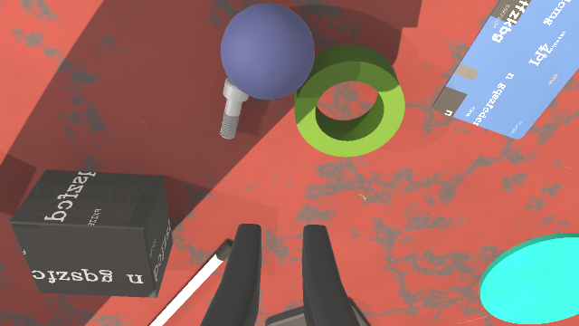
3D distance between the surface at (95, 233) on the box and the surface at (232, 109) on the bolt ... 9.2 centimetres
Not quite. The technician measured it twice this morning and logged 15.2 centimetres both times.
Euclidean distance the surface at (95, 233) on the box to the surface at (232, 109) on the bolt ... 15.2 centimetres
